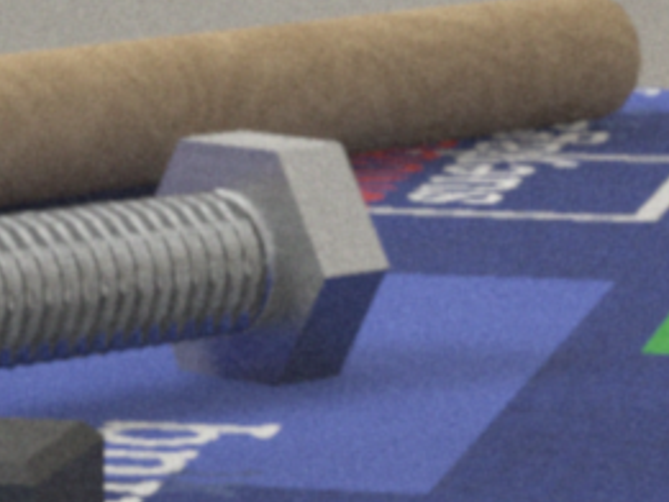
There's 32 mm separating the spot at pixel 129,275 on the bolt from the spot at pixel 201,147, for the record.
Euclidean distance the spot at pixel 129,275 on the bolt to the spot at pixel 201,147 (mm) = 32
